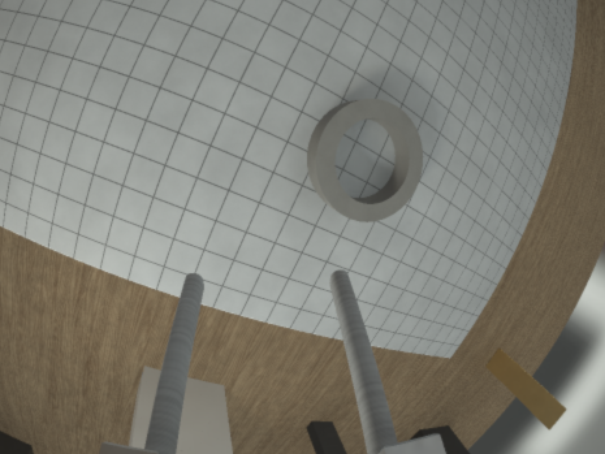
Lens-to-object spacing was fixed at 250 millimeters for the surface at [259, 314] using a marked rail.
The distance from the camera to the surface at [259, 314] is 250 millimeters.
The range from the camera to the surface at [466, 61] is 234 millimeters.
